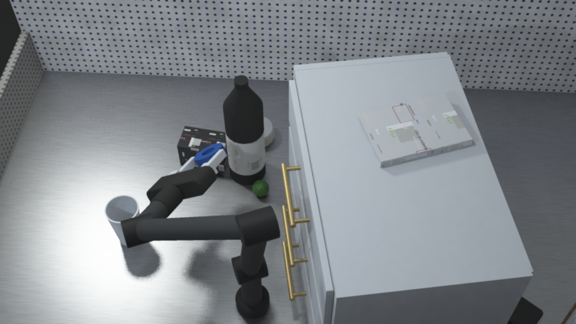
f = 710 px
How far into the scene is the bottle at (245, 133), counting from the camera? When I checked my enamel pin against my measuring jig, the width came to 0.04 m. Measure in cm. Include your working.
Actual span ≈ 8.5 cm
Endpoints: (225, 131), (263, 129)
Apparent span = √((263 - 225)² + (131 - 129)²) = 38 px
Distance from the camera = focal length × actual span / apparent span = 710 × 8.5 / 38 = 158.8 cm
